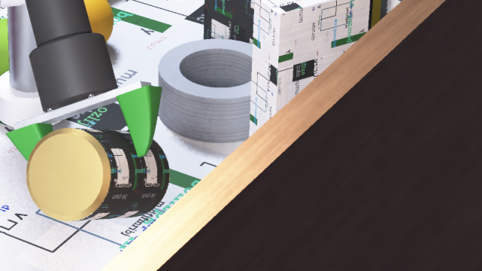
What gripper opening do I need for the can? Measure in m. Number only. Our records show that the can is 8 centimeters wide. 0.08
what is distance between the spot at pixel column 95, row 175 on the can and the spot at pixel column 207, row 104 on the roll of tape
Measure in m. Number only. 0.49
